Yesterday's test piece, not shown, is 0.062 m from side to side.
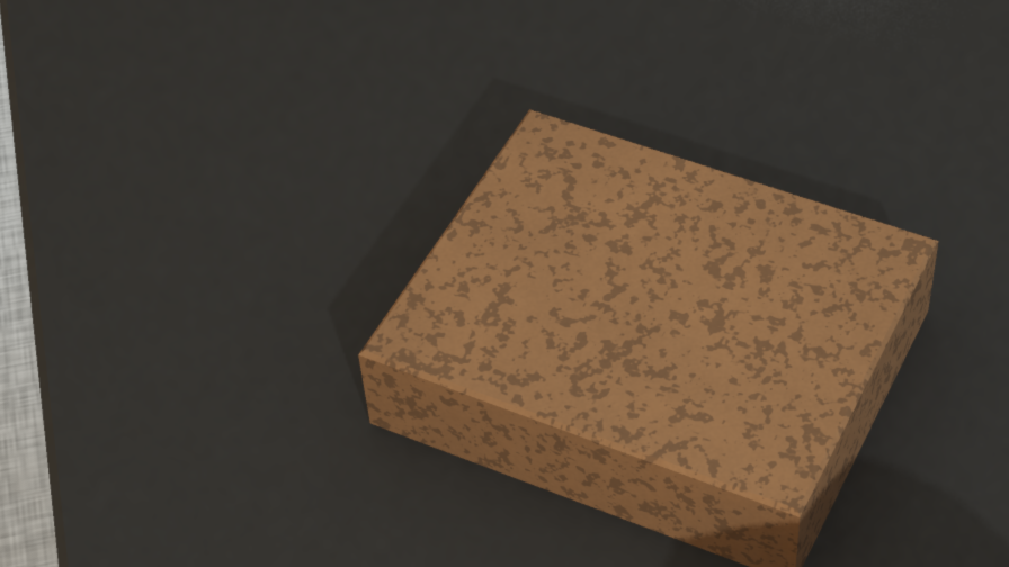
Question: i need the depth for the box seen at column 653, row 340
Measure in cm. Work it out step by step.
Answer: Physical size ≈ 8.7 cm
Edge pixels: (432, 248), (876, 416)
Size in pixels = sqrt((876 - 432)^2 + (416 - 248)^2) = 475 px
Focal length ≈ 2140 px
Distance from the camera = focal length * physical size / size in pixels = 2140 * 8.7 / 475 = 39.2 cm
